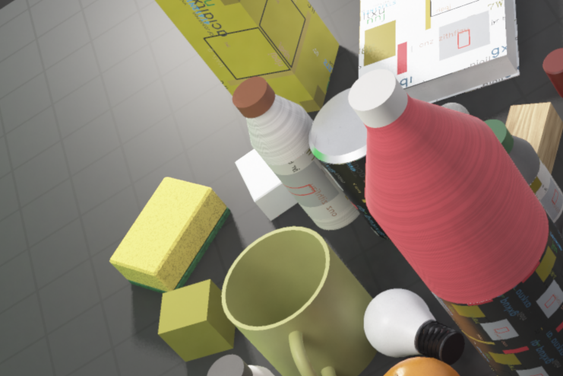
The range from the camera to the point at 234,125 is 152 cm.
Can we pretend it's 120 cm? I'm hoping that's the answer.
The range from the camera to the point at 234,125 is 152 cm.
